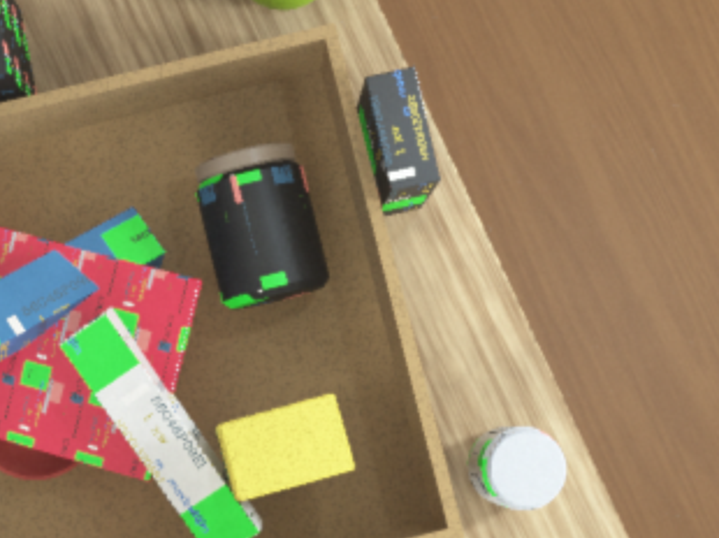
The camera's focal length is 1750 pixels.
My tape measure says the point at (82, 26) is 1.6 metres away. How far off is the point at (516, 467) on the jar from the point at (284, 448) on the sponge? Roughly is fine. I get 0.2 metres.
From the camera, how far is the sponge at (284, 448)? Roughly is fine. The camera is 1.5 metres from the sponge at (284, 448).
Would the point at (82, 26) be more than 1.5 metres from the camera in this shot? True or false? true
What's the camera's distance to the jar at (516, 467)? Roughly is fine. Depth: 1.5 metres.
